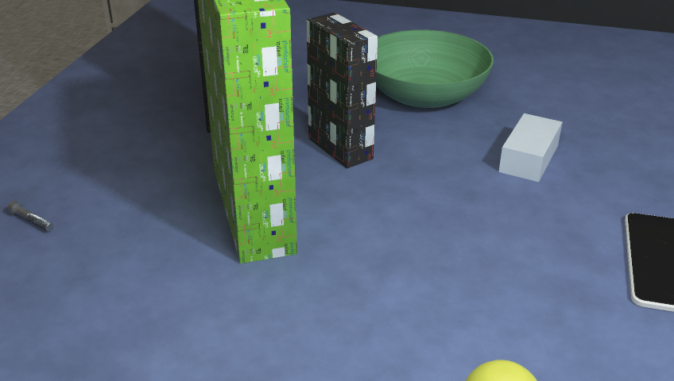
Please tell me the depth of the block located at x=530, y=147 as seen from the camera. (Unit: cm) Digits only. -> 98.6
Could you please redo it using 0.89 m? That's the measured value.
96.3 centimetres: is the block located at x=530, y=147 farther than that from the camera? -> No
